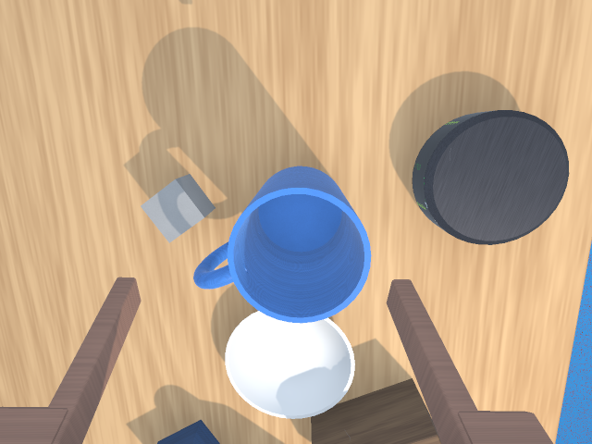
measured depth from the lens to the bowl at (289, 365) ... 30.6 cm
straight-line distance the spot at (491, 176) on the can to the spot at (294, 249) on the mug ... 13.9 cm
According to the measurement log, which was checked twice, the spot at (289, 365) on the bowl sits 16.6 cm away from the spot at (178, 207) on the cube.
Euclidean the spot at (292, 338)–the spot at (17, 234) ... 25.2 cm
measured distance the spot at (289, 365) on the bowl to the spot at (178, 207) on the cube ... 16.6 cm
